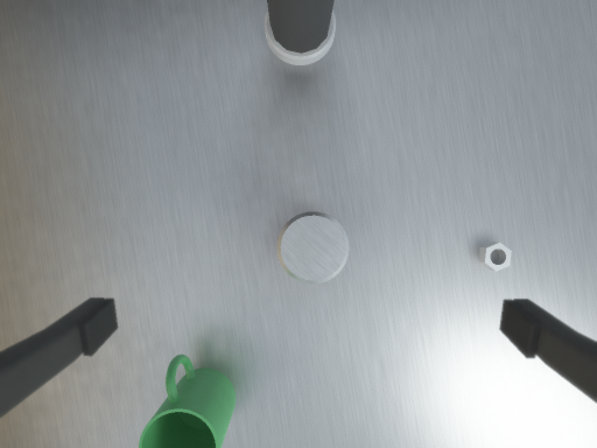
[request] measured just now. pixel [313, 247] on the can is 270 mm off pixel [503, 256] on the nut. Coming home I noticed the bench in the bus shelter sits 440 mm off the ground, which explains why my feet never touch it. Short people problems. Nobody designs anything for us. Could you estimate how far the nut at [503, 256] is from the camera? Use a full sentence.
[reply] The distance from the camera to the nut at [503, 256] is 499 mm.
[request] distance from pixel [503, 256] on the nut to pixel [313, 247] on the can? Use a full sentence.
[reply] Measured point to point, pixel [503, 256] on the nut and pixel [313, 247] on the can are 270 mm apart.
